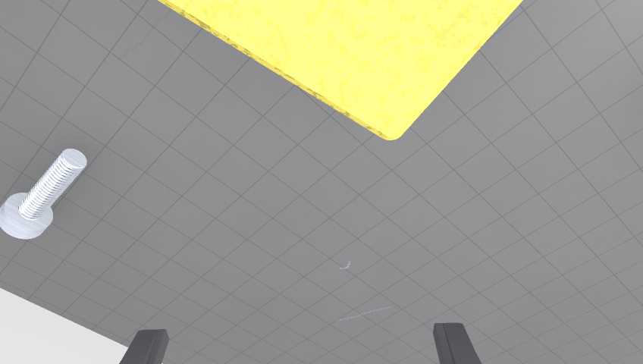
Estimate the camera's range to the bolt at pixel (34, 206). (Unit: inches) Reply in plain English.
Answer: The bolt at pixel (34, 206) has a depth from the camera of 5.9 inches.
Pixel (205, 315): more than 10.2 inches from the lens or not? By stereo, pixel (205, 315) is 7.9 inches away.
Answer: no
